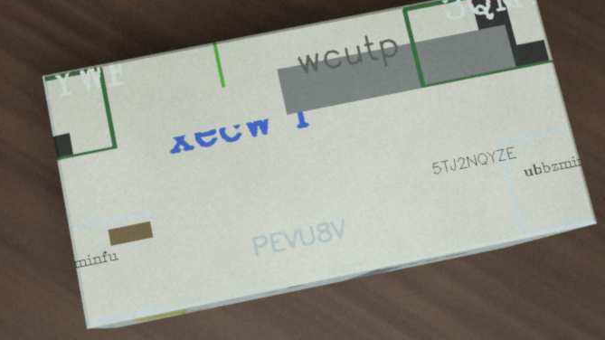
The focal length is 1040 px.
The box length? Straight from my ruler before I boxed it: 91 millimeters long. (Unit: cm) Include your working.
Actual size = 9.1 cm (from the question)
Answer: 9.1 cm
